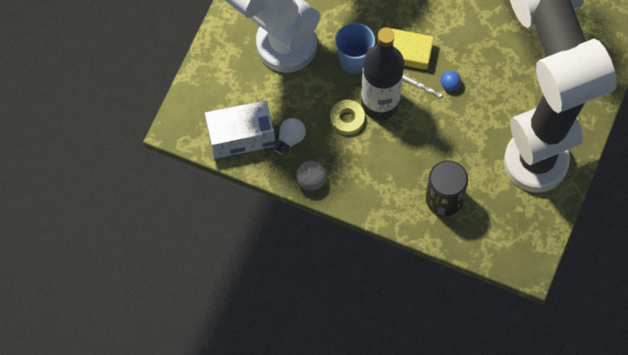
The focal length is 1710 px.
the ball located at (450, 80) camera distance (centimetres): 333
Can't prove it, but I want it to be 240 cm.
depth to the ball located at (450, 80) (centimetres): 333
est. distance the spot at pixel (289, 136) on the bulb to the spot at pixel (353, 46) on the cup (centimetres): 24
